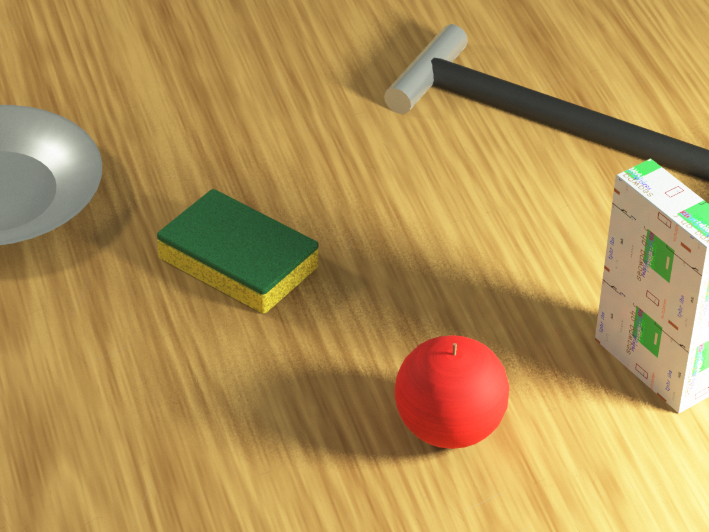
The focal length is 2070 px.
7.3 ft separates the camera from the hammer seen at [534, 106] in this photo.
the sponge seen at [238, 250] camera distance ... 6.7 ft
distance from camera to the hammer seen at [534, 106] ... 7.3 ft
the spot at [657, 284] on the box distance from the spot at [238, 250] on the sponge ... 1.4 ft
